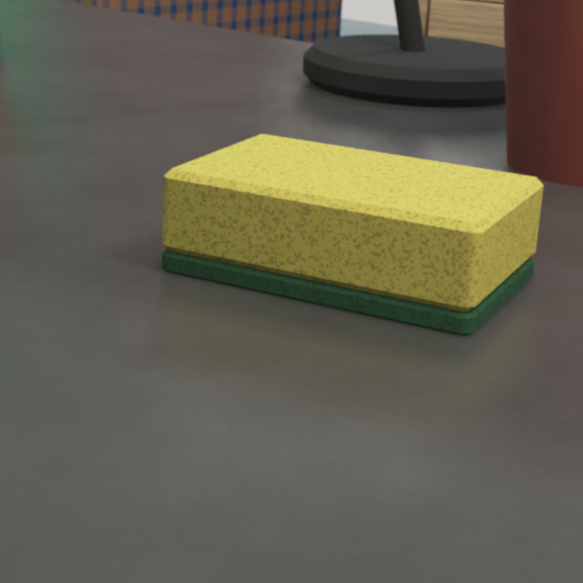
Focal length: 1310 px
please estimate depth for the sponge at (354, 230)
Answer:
Approx. 333 millimetres
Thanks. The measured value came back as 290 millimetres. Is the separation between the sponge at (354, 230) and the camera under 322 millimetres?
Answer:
Yes
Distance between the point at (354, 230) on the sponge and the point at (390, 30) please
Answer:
Approx. 4781 millimetres
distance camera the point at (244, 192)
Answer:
Approx. 300 millimetres
